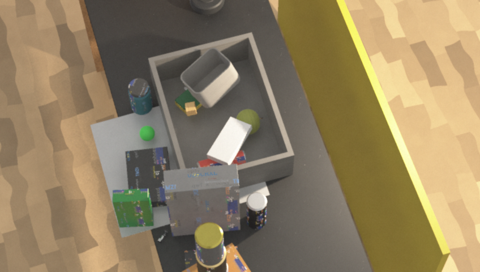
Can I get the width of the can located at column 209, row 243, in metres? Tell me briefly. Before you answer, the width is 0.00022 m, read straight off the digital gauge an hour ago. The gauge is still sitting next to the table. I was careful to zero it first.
It looks closer to 0.06 m, so I'd double-check that 0.00022 m.
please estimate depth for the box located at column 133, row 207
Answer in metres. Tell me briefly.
Maybe 2.79 m.
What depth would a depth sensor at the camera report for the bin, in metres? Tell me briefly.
Maybe 3.06 m.
